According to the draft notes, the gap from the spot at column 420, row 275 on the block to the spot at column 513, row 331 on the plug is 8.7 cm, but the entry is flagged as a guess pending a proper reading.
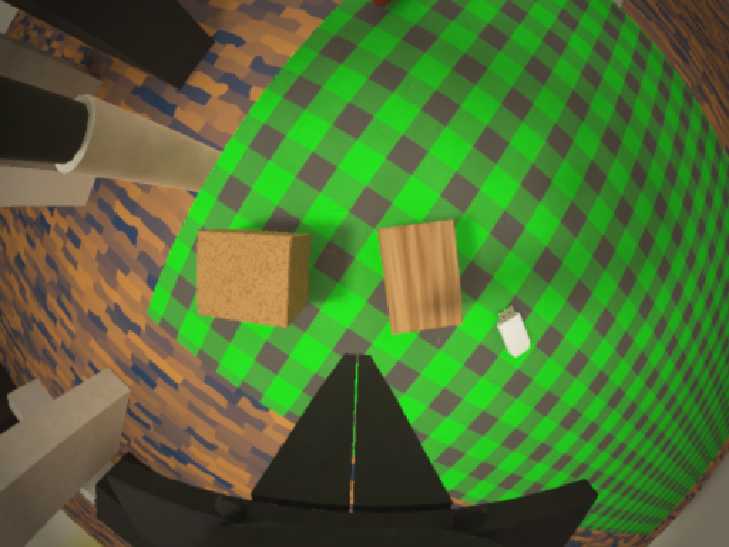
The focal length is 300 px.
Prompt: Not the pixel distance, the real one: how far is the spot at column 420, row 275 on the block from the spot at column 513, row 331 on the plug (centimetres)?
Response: 10.6

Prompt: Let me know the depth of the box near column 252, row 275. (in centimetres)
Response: 16.9

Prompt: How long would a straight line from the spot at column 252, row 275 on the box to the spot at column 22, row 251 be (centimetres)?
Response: 211.2

